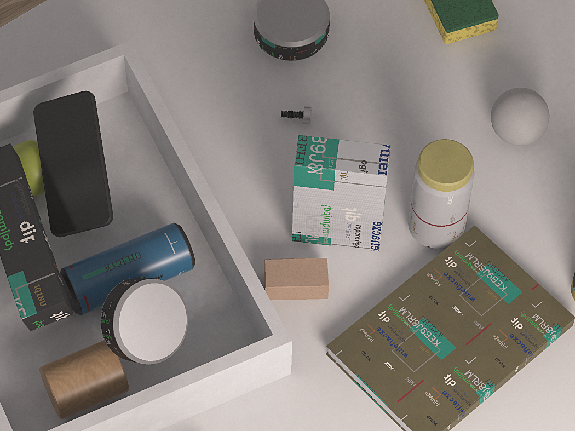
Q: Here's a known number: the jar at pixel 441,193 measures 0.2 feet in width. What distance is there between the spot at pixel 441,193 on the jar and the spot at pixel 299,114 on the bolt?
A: 0.8 feet
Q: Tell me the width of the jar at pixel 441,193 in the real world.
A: 0.2 feet
